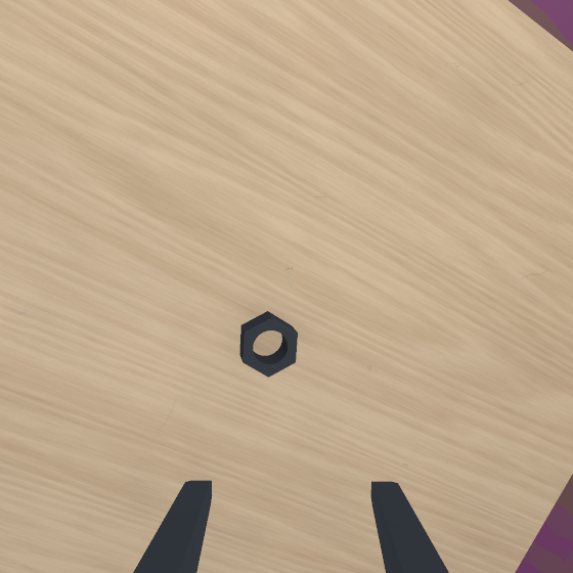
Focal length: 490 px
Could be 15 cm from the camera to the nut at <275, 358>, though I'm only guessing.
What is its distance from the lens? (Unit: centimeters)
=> 18.1
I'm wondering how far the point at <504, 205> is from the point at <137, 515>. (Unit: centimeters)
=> 18.6
